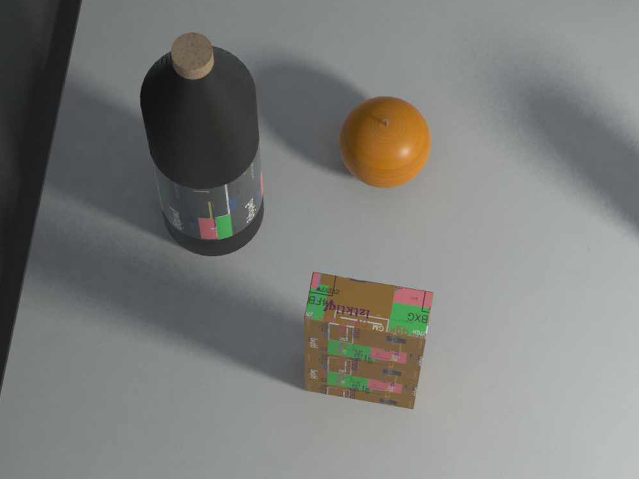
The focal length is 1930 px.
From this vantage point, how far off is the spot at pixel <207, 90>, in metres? 1.4 metres
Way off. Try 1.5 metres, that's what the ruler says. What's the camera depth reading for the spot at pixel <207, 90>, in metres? 1.5 metres
